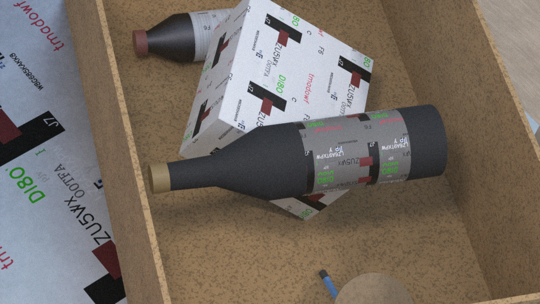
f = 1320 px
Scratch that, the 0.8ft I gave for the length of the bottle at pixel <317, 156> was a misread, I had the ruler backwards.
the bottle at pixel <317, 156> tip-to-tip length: 1ft
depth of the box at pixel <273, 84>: 4.6ft
